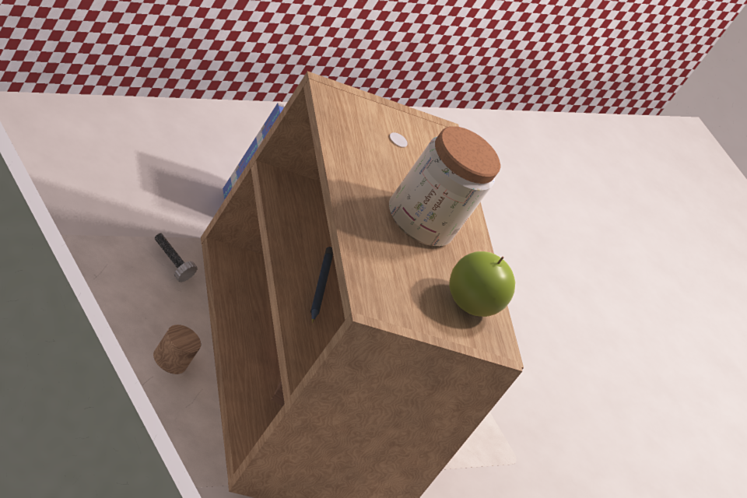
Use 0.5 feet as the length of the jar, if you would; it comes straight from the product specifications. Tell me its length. 0.5 feet end to end.
